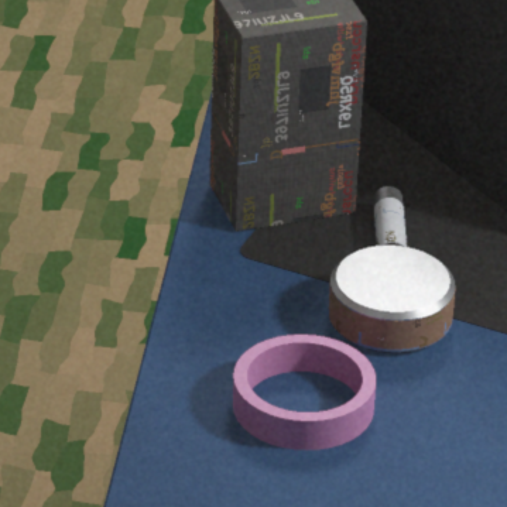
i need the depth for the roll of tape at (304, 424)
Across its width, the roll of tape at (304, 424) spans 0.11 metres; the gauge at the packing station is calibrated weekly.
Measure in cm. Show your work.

Real size ≈ 11.0 cm (as stated)
Endpoints: (233, 392), (374, 392)
Apparent size = 374 - 233 = 141 px
Focal length ≈ 2920 px
Distance from the camera = focal length * real size / apparent size = 2920 * 11.0 / 141 = 227.8 cm
